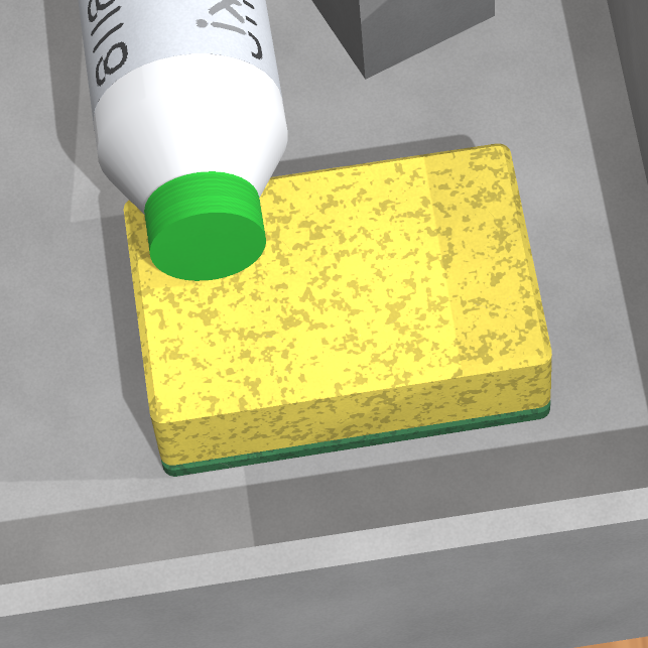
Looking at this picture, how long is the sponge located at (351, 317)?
around 10.4cm
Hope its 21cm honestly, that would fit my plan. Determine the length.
around 10.4cm
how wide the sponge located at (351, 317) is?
7.5cm, roughly.
